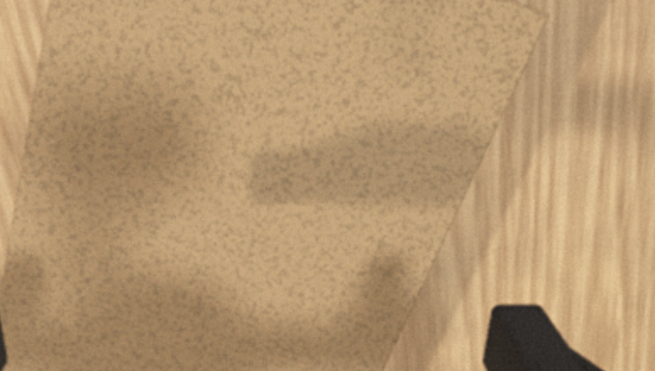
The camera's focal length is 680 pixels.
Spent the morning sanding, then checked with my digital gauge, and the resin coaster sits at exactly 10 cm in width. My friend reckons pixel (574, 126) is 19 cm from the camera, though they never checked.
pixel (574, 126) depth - 25.9 cm
